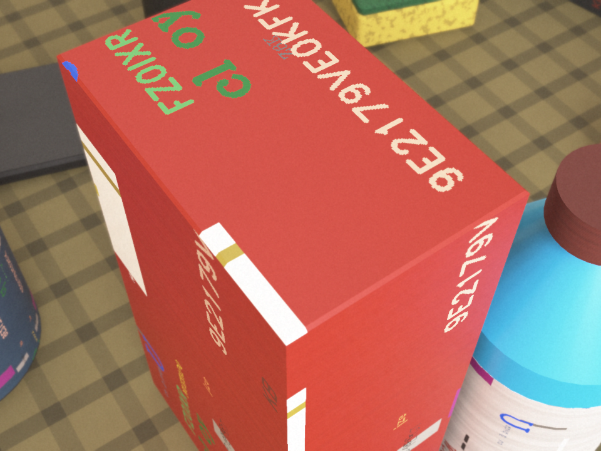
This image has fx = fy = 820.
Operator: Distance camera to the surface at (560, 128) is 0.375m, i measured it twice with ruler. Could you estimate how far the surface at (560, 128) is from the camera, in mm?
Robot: 375 mm
